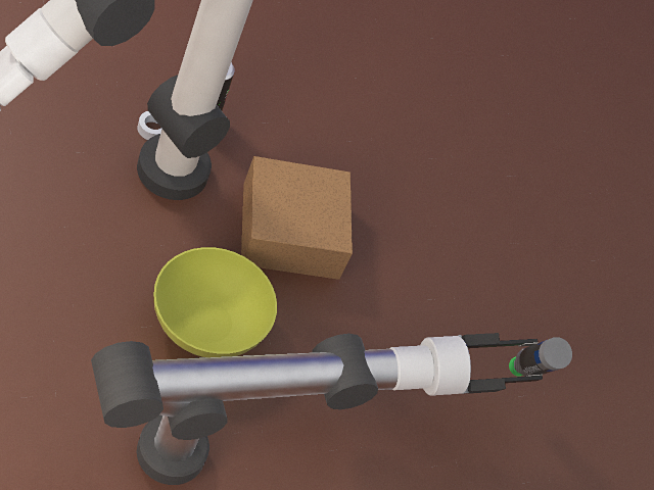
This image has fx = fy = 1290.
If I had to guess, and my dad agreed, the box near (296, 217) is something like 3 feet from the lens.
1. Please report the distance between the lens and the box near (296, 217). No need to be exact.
7 feet
